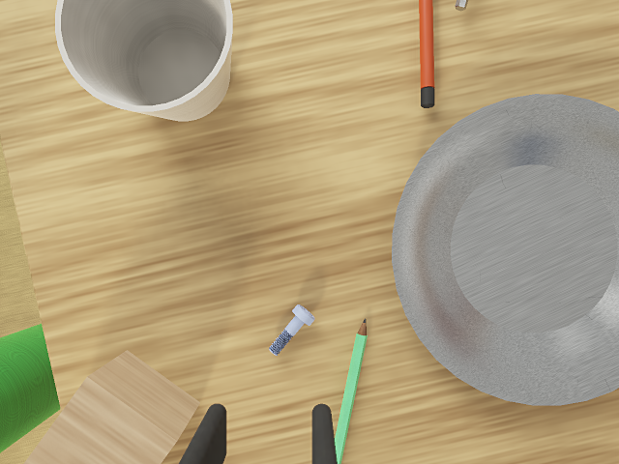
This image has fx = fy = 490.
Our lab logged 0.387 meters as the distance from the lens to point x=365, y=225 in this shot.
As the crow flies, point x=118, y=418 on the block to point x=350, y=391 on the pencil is 0.167 meters.
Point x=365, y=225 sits 0.387 meters from the camera.
